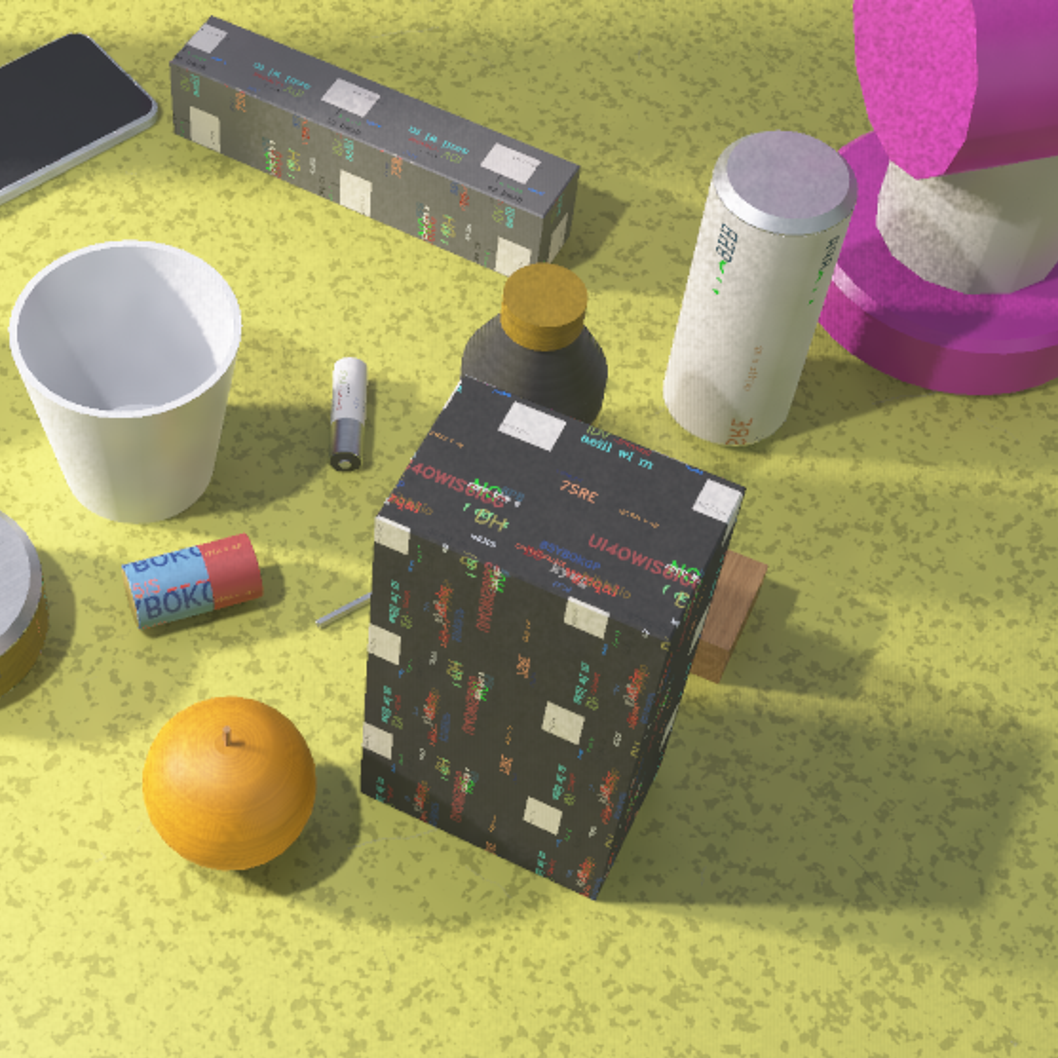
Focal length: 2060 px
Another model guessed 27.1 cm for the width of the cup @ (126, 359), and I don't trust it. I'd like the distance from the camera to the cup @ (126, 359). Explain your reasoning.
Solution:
Actual size ≈ 8.2 cm
Opposite edges: (14, 356), (226, 400)
Size in the image = √((226 - 14)² + (400 - 356)²) = 217 px
Distance = focal length × actual size / size in the image = 2060 × 8.2 / 217 = 77.8 cm
